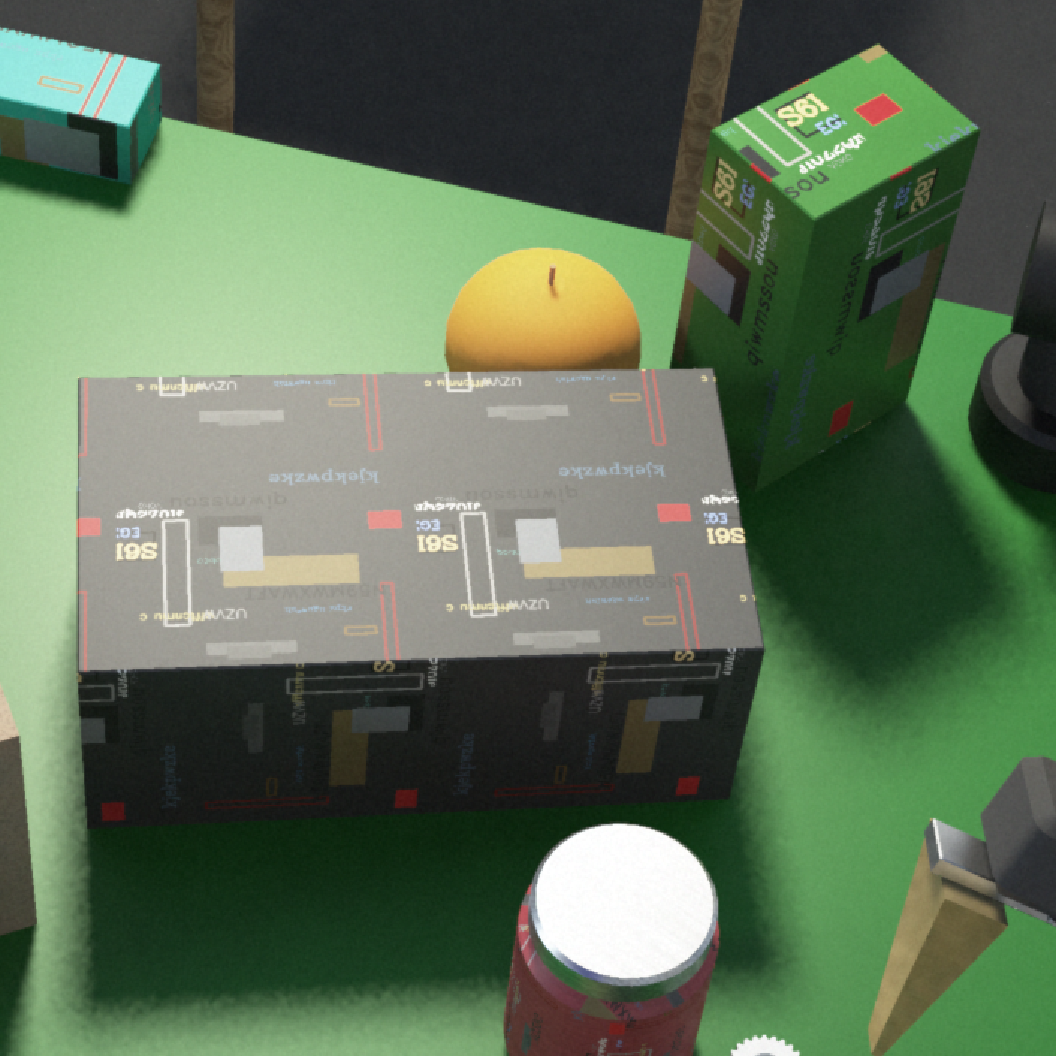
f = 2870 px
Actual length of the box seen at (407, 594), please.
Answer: ~24.3cm
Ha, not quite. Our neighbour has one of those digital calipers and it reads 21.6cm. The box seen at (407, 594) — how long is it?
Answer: 21.6cm
